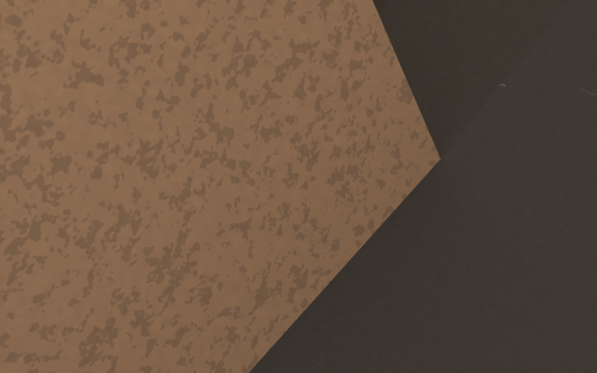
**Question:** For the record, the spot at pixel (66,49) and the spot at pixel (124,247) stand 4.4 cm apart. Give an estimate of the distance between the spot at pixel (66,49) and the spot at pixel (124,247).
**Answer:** 4.4 cm.

